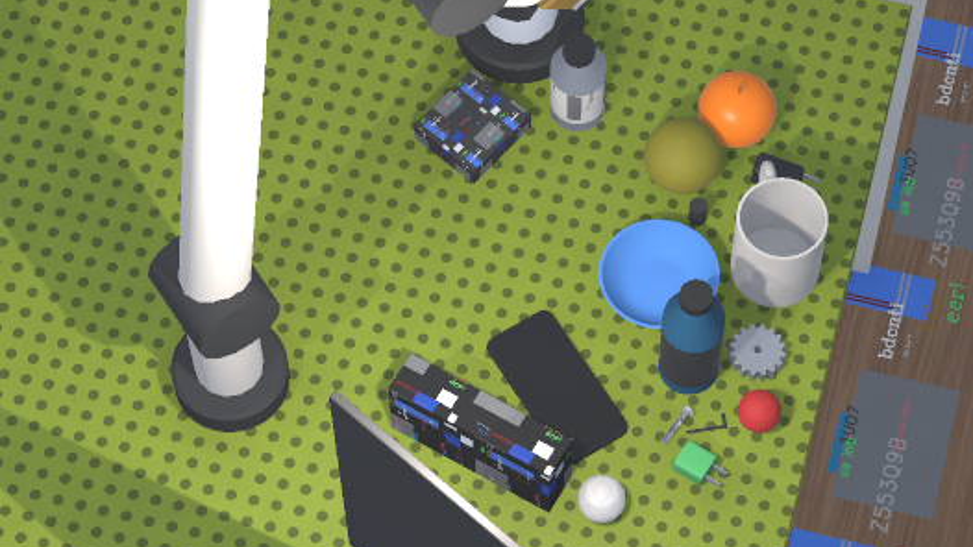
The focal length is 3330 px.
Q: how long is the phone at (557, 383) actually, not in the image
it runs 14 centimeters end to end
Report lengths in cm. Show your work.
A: True span = 14.0 cm (your figure)
So the length is 14.0 cm.
